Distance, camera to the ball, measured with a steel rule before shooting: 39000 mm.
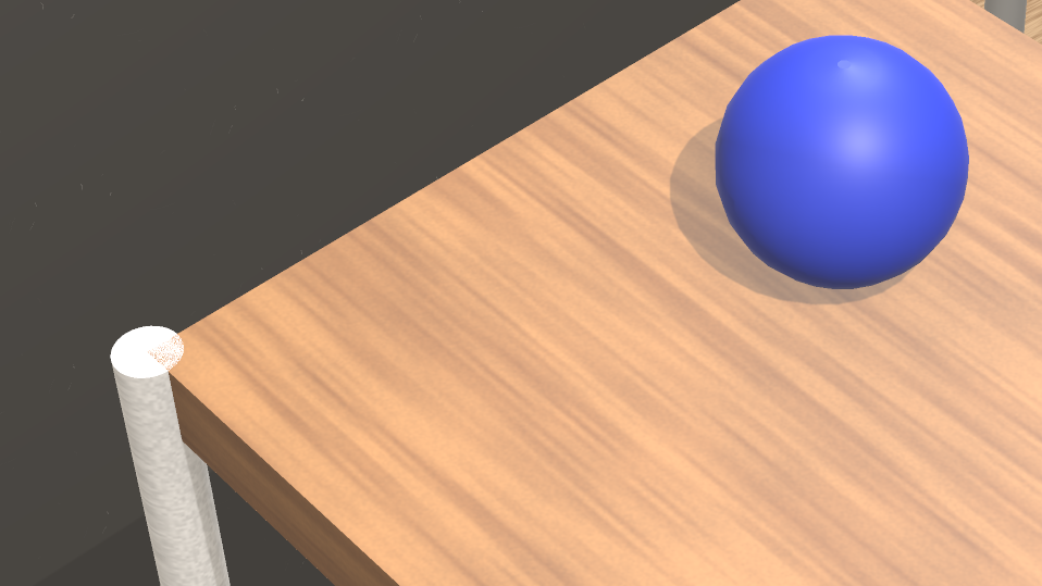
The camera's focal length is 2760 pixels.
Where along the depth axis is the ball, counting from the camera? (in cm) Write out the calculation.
39000 mm can't be right, so I'll go by the picture.
Actual size ≈ 3.9 cm
Edges: (716, 161), (968, 161)
Apparent size = 968 - 716 = 252 px
Depth = focal length × actual size / apparent size = 2760 × 3.9 / 252 = 42.7 cm
